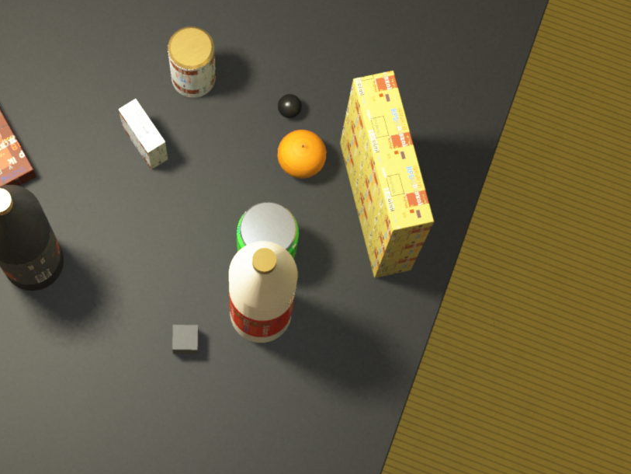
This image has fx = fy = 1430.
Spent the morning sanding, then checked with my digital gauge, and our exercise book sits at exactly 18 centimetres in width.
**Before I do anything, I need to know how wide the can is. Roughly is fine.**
about 6 centimetres

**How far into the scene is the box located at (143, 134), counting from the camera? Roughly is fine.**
about 204 centimetres

